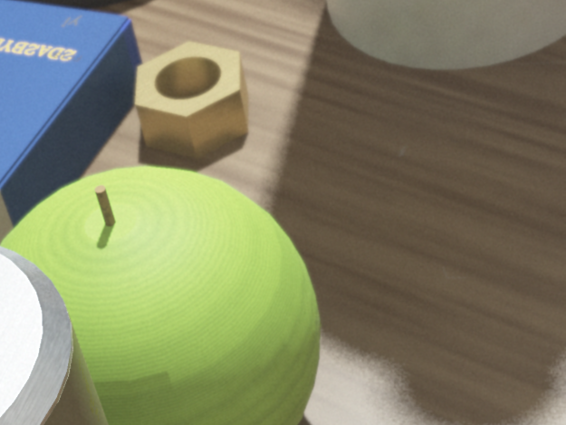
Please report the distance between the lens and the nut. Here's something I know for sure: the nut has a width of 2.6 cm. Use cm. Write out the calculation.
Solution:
Actual size ≈ 2.6 cm (given)
Opposite edges: (137, 111), (246, 89)
Size in pixels = √((246 - 137)² + (111 - 89)²) = 111 px
Focal length ≈ 1550 px
Distance from the camera = focal length · actual size / size in pixels = 1550 · 2.6 / 111 = 36.3 cm
